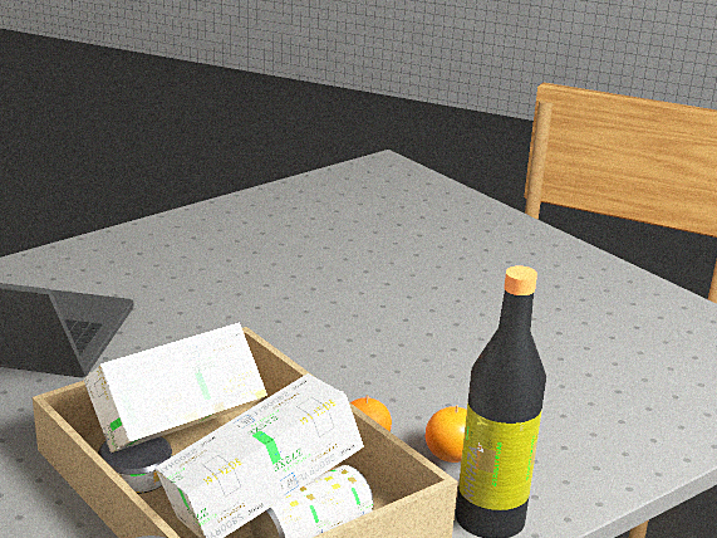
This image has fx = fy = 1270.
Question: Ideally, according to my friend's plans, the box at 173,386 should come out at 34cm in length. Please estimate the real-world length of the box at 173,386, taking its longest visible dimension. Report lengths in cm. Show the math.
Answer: Depth ≈ 144.6 cm
Edge pixels: (95, 411), (253, 359)
Size in pixels = √((253 − 95)² + (411 − 359)²) = 166 px
Physical size = depth × size in pixels / focal length = 144.6 × 166 / 1270 = 18.9 cm
